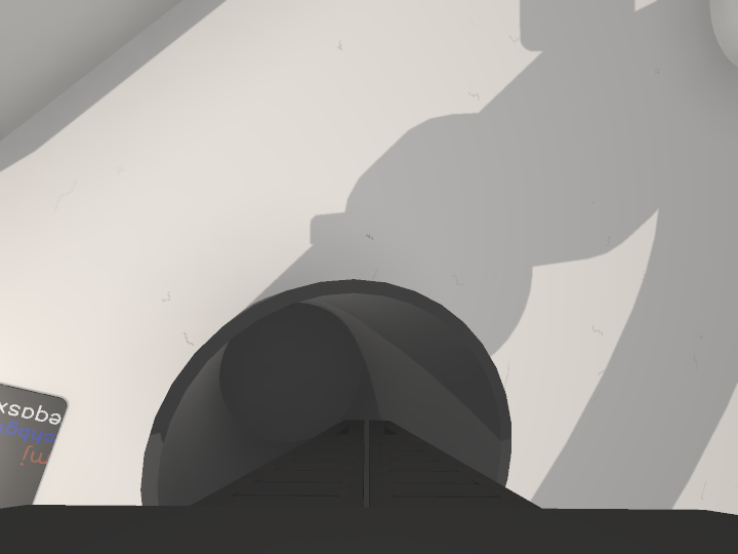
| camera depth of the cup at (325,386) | 188 mm. |
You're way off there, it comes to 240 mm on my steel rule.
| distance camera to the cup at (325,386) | 240 mm. |
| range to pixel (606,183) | 285 mm. |
